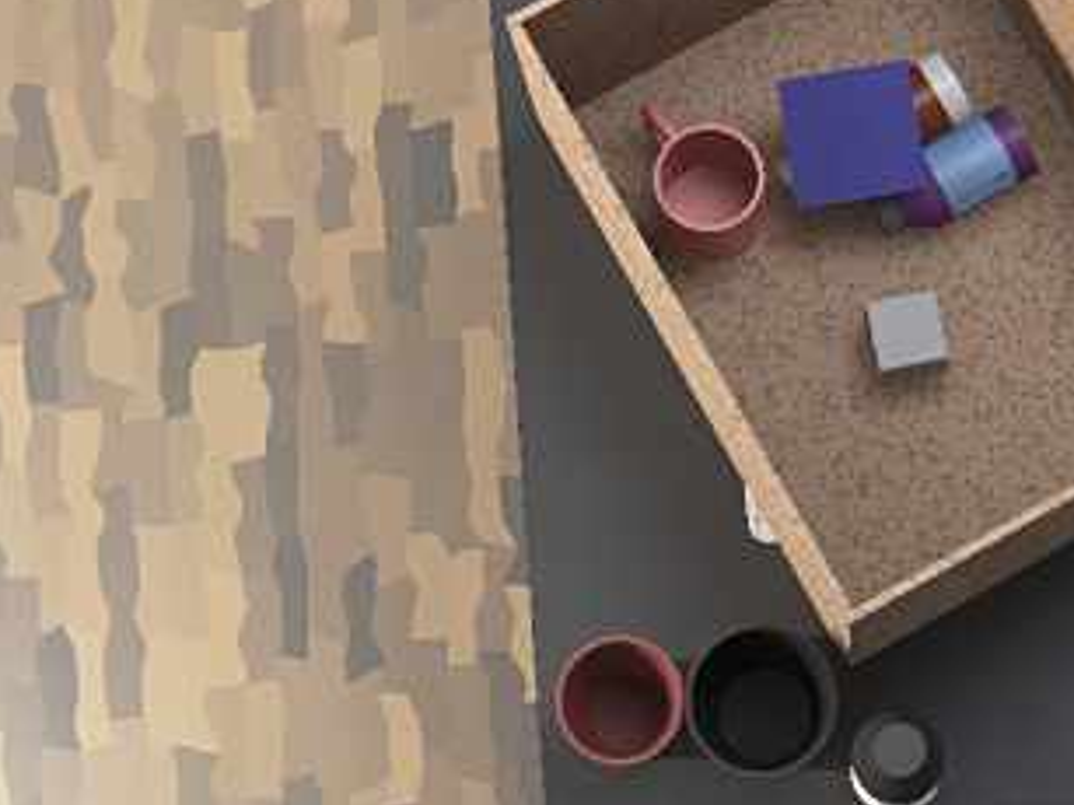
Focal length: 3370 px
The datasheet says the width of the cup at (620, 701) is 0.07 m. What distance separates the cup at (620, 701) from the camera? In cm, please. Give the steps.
Physical span ≈ 7.0 cm (from the question)
Endpoints: (557, 700), (683, 700)
Apparent span = 683 - 557 = 126 px
Distance = focal length × physical span / apparent span = 3370 × 7.0 / 126 = 187.2 cm
